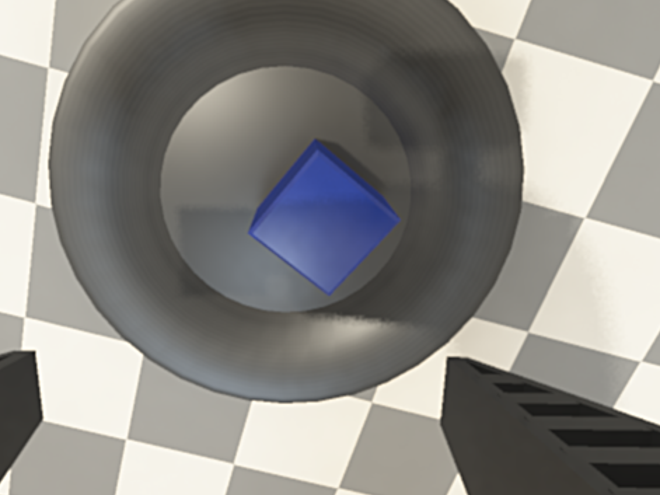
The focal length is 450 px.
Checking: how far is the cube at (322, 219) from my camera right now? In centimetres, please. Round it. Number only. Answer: 15
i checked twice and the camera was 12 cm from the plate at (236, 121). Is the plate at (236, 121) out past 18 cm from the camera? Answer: No.
